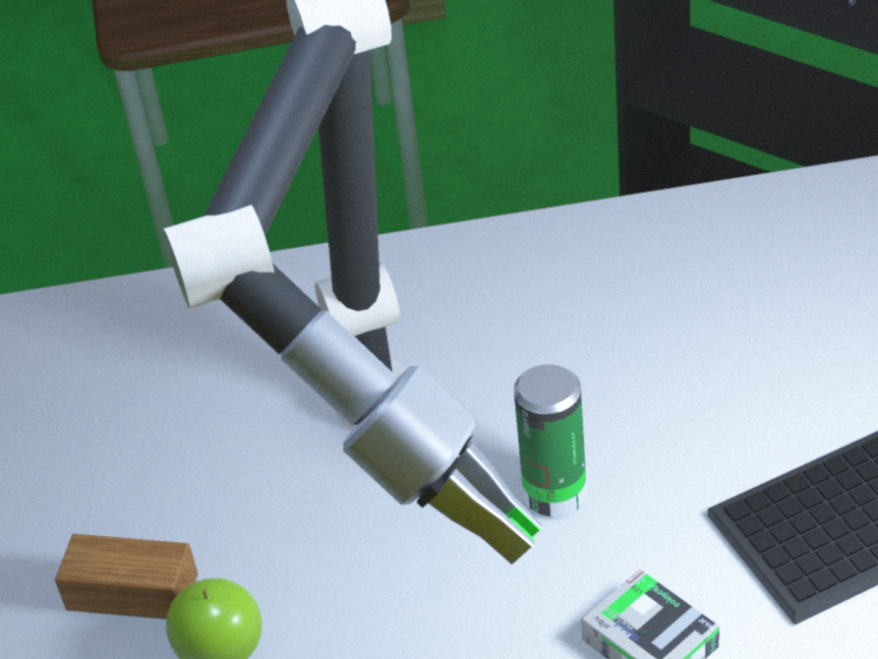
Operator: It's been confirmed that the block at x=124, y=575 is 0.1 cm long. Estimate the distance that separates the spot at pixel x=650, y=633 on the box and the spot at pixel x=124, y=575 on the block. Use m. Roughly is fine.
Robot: 0.4 metres.
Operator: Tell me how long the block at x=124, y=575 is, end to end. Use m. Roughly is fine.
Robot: 0.1 cm can't be right. It looks like about 0.1 metres.
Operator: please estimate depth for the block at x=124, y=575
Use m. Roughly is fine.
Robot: 1.6 metres.
